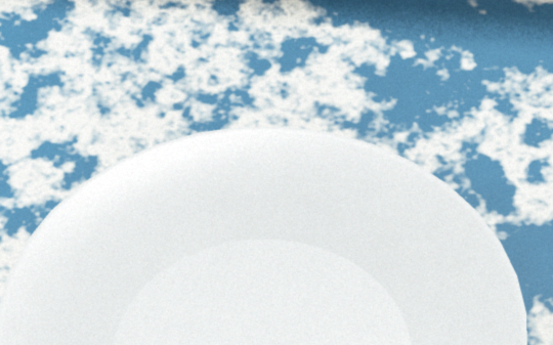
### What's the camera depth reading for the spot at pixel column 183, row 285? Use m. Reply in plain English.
The camera is 1.62 metres from the spot at pixel column 183, row 285.

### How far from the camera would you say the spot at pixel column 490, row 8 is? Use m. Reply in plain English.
The spot at pixel column 490, row 8 sits about 1.72 metres away.

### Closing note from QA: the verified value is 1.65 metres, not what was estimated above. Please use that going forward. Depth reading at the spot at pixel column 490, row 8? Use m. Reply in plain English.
Depth: 1.65 metres.

